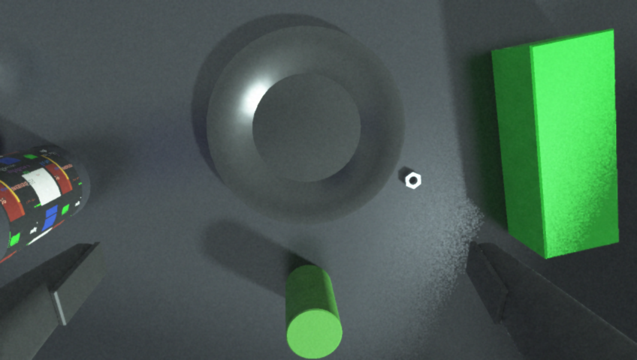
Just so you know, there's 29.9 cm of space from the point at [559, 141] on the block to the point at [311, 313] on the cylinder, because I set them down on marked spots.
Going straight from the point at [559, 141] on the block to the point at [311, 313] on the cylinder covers 29.9 cm.
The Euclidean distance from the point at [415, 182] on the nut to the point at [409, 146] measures 4.3 cm.
